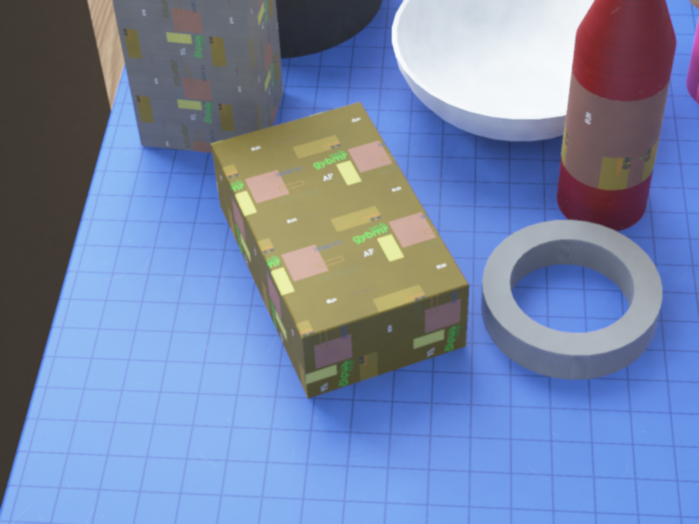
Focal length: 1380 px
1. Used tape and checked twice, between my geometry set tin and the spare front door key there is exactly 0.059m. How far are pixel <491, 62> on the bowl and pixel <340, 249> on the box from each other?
About 0.263m
